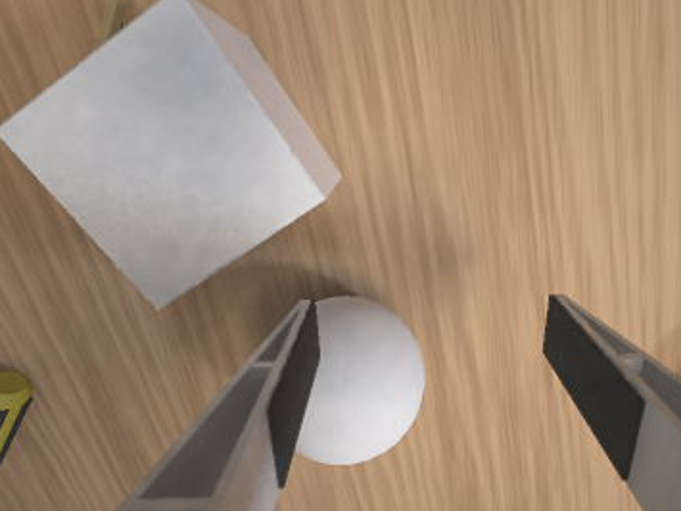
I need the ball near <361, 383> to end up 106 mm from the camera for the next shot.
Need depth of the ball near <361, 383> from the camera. 122 mm.
